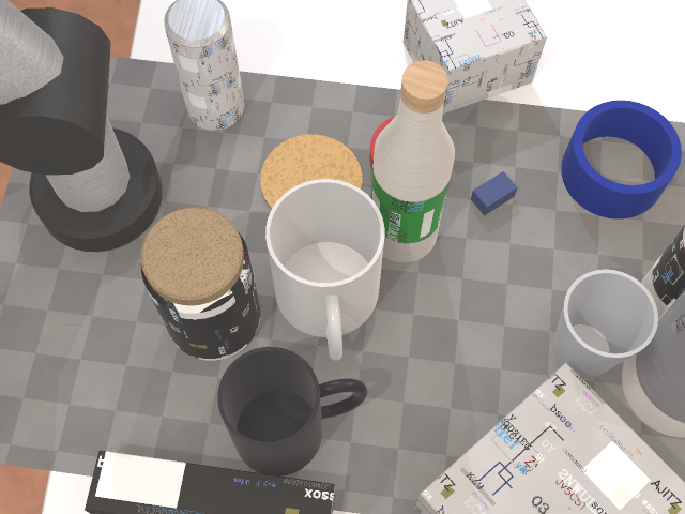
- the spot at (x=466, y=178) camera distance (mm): 850
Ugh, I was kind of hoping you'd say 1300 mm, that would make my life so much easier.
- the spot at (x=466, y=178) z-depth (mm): 850
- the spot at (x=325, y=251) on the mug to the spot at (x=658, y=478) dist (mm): 322
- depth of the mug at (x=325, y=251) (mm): 816
